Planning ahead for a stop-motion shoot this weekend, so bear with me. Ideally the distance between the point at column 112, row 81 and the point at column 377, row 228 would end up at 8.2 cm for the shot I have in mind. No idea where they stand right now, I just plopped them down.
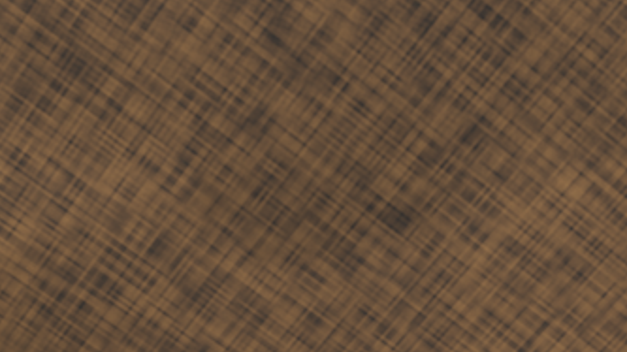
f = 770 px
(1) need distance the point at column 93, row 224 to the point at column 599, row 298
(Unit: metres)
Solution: 0.117m
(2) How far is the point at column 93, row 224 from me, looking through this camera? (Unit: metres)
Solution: 0.175m
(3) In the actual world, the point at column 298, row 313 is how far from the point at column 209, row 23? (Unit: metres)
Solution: 0.068m
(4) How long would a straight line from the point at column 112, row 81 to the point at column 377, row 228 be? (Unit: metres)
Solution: 0.066m
